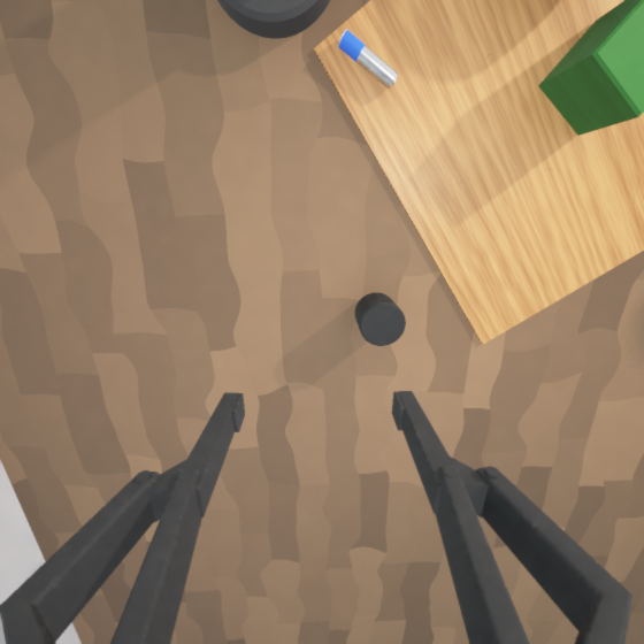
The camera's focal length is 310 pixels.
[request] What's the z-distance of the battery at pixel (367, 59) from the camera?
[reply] 0.209 meters
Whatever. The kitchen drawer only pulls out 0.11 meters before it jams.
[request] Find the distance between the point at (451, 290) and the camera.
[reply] 0.274 meters
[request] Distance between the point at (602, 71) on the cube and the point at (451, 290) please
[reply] 0.159 meters
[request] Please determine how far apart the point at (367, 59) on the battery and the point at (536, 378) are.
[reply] 0.31 meters
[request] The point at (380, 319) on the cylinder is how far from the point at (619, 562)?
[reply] 0.477 meters
